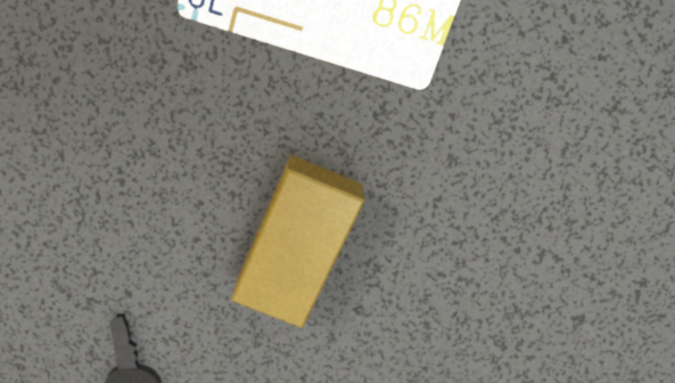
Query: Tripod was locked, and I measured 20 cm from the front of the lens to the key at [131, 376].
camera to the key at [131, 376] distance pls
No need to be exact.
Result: 20 cm
